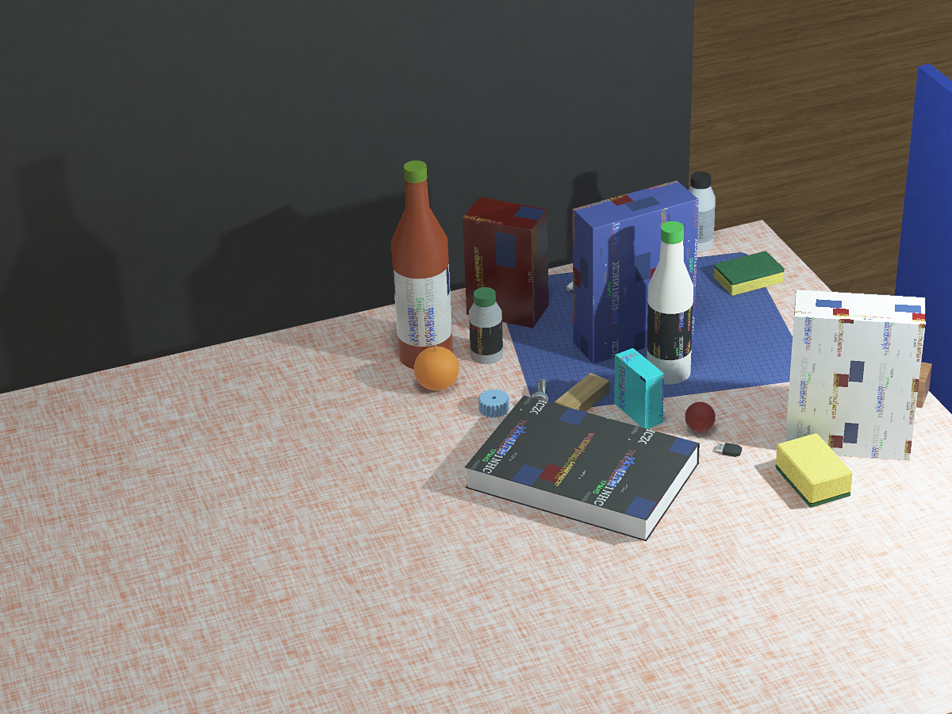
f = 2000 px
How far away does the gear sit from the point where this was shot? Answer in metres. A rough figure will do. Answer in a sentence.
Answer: The distance from the camera to the gear is 2.7 metres.
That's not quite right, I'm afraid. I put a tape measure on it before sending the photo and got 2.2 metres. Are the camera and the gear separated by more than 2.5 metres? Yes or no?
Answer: No.
